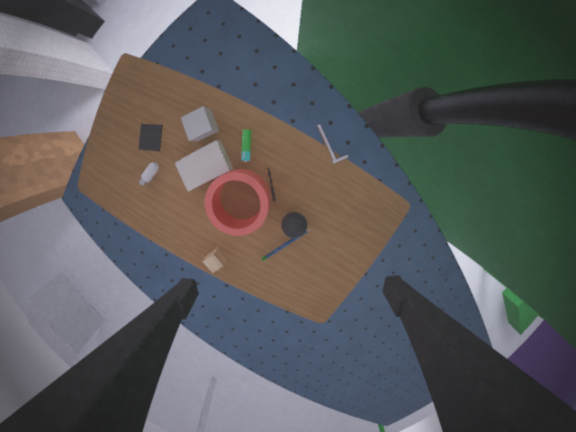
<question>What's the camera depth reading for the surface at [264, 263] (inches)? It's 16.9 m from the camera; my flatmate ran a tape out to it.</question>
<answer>16.9 m can't be right. It looks like about 16.9 inches.</answer>
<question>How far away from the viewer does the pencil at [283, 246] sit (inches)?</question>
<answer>Approximately 16.2 inches.</answer>
